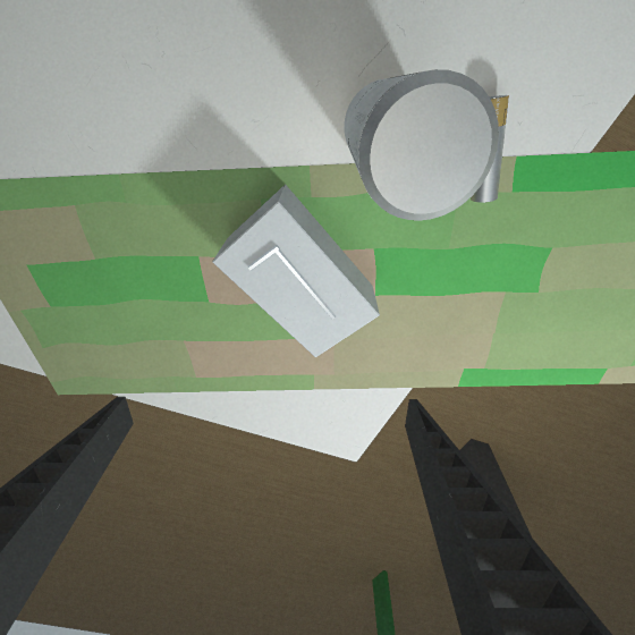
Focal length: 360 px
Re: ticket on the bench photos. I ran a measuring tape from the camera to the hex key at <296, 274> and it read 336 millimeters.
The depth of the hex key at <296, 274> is 336 millimeters.
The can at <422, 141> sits 177 millimeters from the camera.
